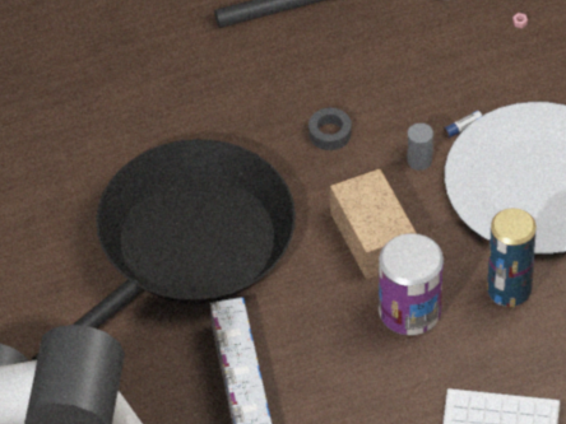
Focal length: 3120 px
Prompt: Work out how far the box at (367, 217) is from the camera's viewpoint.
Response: Approximately 3.73 m.

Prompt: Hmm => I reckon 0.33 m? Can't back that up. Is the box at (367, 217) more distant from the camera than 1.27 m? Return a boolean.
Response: True

